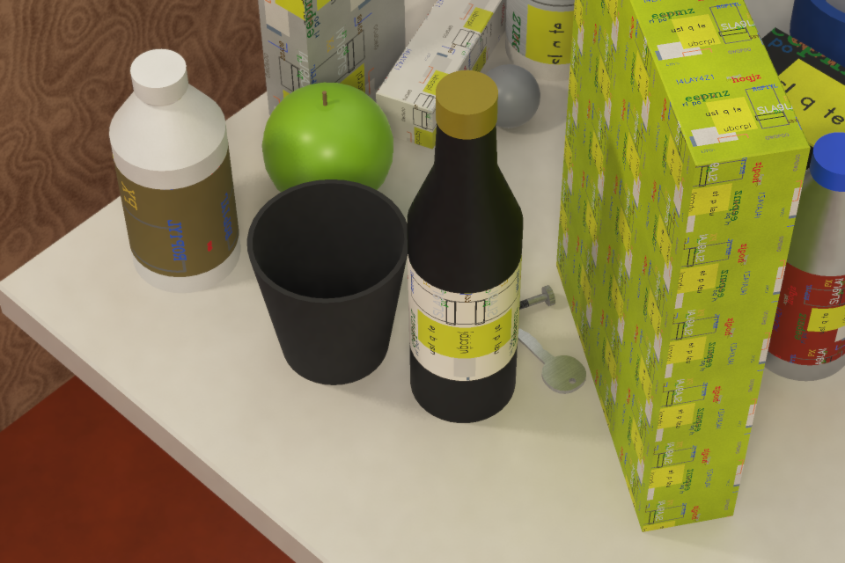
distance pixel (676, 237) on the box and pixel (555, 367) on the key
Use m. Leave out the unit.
0.252

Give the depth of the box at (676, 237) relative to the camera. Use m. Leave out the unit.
0.883

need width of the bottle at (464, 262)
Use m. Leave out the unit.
0.058

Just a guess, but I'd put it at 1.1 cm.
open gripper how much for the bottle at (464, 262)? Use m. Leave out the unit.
0.058

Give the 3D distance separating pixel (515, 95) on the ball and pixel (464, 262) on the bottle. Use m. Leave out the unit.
0.249

